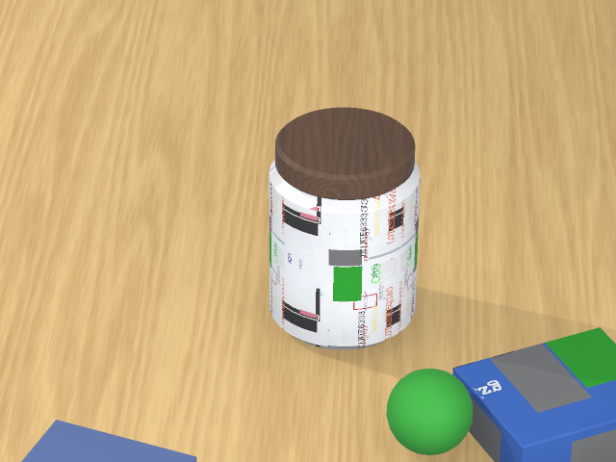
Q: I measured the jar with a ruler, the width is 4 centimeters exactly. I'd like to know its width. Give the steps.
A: Physical span ≈ 4.0 cm (given)
No estimate is needed, so the answer is 4.0 cm.
